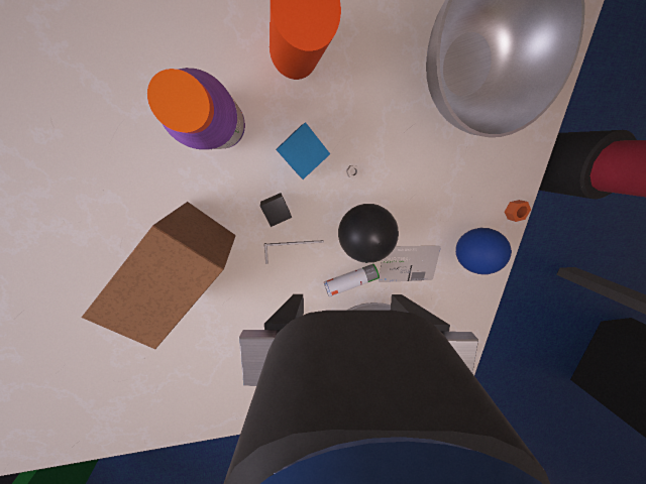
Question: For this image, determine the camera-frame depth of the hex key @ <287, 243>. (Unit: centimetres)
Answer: About 29.9 cm

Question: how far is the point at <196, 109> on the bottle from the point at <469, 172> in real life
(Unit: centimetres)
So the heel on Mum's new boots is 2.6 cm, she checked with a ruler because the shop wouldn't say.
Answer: About 31.5 cm

